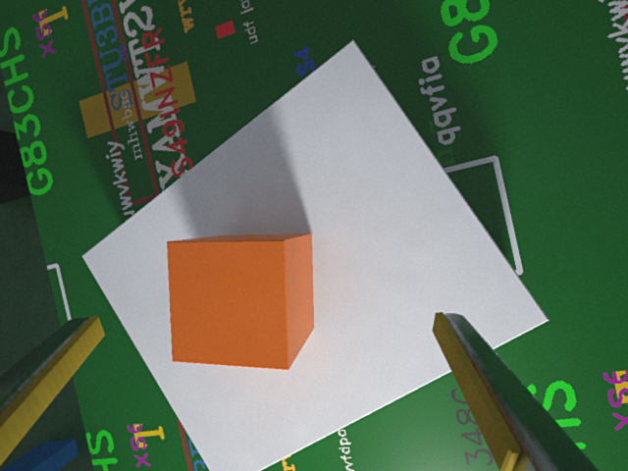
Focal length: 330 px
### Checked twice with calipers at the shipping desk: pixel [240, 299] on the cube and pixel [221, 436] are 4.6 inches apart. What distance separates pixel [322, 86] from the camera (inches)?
6.8

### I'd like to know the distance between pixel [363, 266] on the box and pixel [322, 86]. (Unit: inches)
3.8

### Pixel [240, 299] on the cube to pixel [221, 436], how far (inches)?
4.6

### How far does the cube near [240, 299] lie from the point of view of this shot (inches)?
5.2

